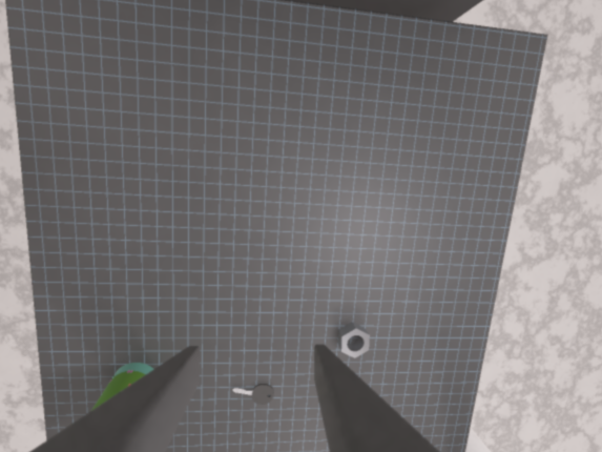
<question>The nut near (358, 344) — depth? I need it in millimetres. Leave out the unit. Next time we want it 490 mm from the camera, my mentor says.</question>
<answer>390</answer>
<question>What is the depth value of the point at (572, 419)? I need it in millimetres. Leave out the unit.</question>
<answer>1696</answer>
